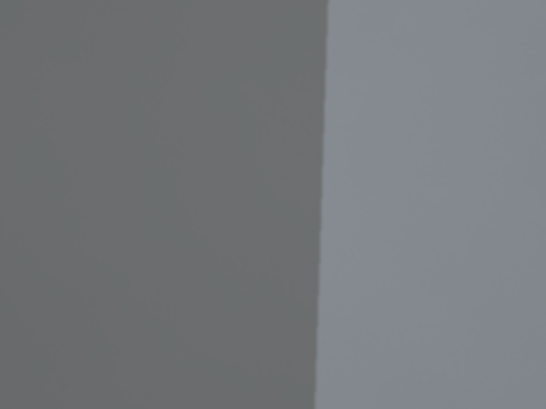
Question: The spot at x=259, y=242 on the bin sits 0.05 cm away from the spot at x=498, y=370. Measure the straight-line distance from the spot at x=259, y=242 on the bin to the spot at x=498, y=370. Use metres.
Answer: I think there's been a mix-up: it looks like 0.05 metres, not 0.05 cm.

